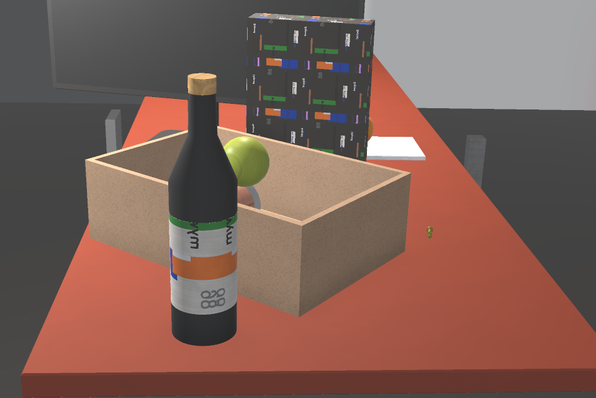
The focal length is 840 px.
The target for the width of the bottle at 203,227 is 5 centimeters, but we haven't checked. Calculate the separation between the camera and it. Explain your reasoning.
Real size ≈ 7.4 cm
Edges: (169, 209), (237, 209)
Size in pixels = 237 - 169 = 68 px
Distance = focal length * real size / size in pixels = 840 * 7.4 / 68 = 91.4 cm
